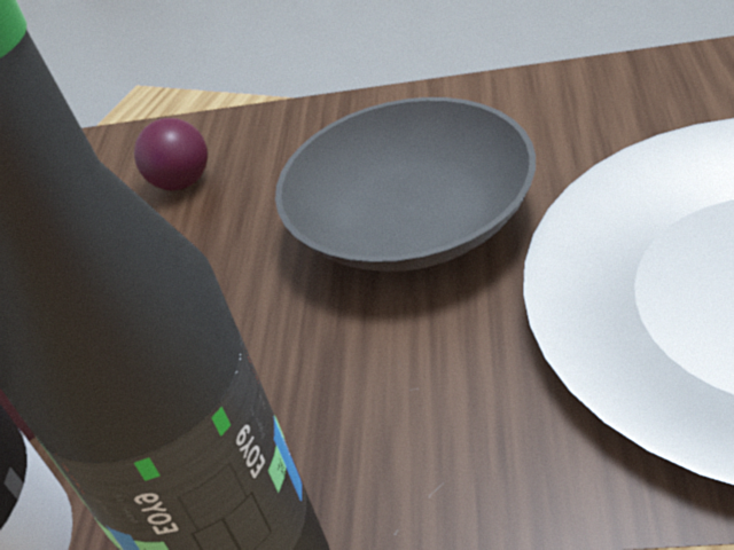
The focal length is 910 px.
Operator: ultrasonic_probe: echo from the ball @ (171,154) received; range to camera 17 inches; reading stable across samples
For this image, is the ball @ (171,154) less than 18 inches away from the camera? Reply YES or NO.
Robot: YES
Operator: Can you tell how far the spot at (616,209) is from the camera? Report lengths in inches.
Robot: It's 15 inches away.
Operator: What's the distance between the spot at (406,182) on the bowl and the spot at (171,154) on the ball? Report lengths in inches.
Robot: 4 inches
